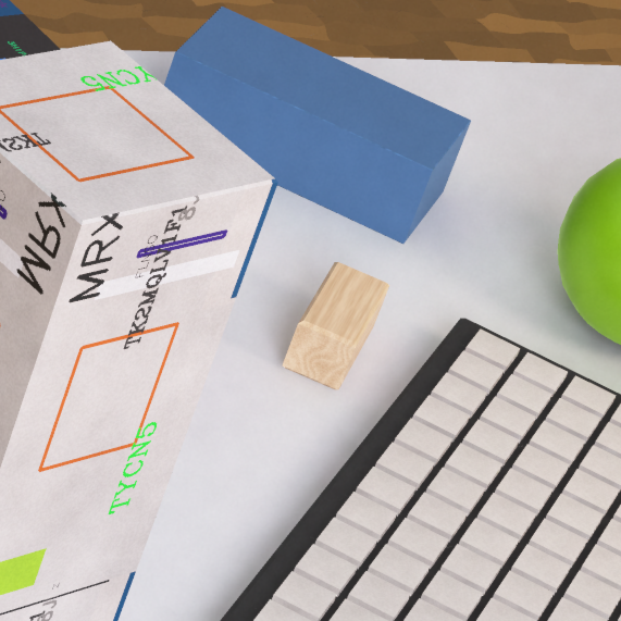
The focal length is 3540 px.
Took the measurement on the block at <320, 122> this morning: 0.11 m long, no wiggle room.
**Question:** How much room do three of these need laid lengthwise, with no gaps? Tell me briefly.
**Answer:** It works out to 0.33 m.

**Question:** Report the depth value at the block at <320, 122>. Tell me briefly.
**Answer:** 1.27 m.

